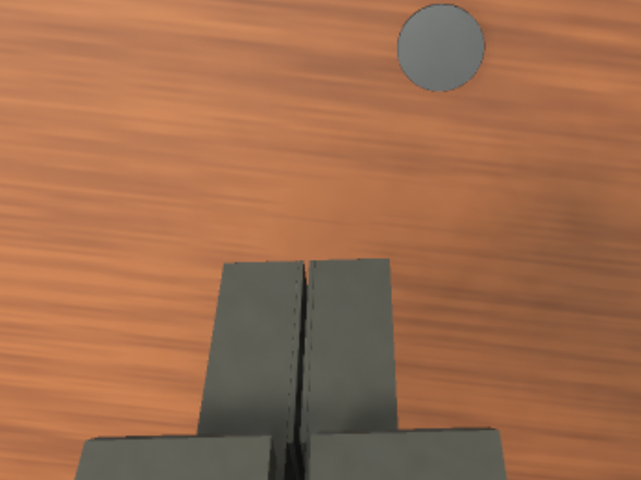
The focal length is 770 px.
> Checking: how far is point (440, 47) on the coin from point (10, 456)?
As the crow flies, point (440, 47) on the coin to point (10, 456) is 7.9 inches.
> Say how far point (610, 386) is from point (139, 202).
A straight line from point (610, 386) to point (139, 202) would be 6.3 inches long.
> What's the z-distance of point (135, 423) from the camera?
Measured from the camera, point (135, 423) is 10.5 inches away.
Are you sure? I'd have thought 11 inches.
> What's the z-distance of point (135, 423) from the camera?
Point (135, 423) is at a depth of 10.5 inches.
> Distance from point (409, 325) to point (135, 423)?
In the real scene, point (135, 423) and point (409, 325) are separated by 3.9 inches, point to point.
